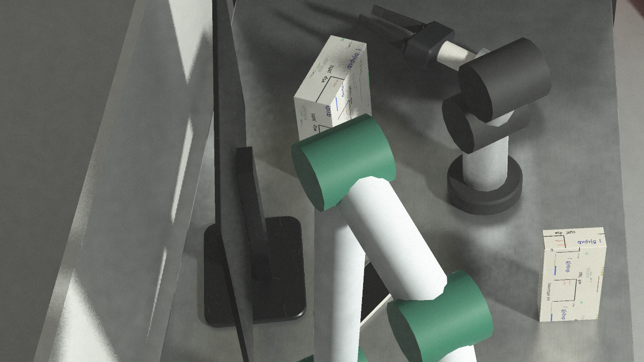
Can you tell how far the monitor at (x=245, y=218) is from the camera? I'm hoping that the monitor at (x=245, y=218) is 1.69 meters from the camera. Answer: 2.16 meters
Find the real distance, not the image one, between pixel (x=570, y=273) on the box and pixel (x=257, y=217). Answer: 0.5 meters
